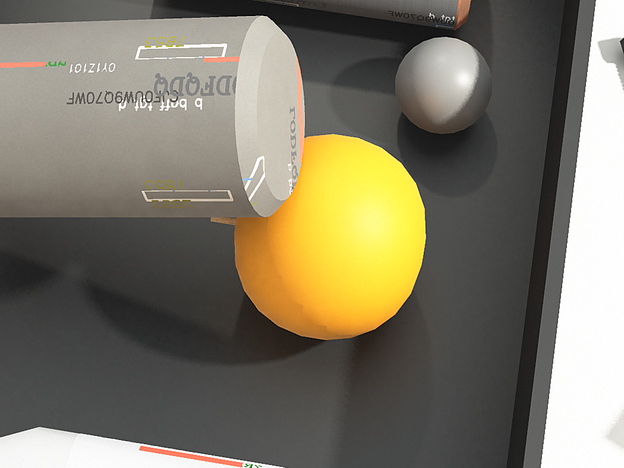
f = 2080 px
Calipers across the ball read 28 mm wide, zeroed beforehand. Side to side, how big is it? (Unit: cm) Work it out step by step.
Real size ≈ 2.8 cm, as given
Answer: 2.8 cm
